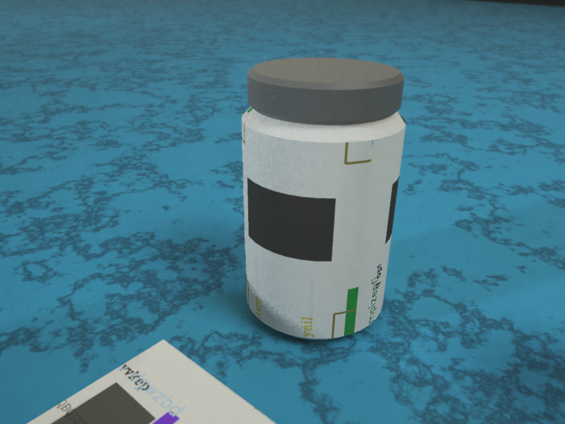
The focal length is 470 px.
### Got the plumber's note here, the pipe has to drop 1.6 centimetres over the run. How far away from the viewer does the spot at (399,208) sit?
about 34.2 centimetres

